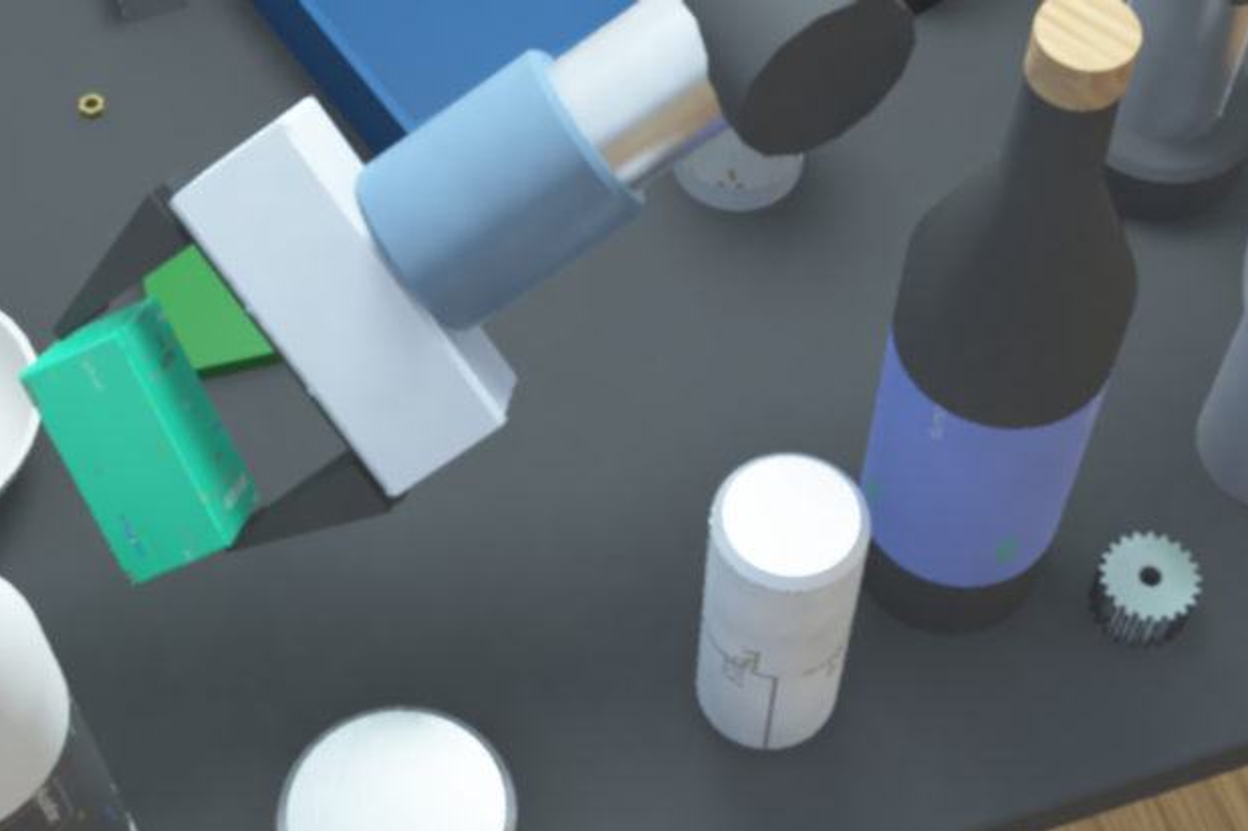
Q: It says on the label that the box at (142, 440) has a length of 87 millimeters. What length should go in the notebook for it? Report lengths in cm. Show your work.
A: Actual size = 8.7 cm (from the question)
So the length is 8.7 cm.
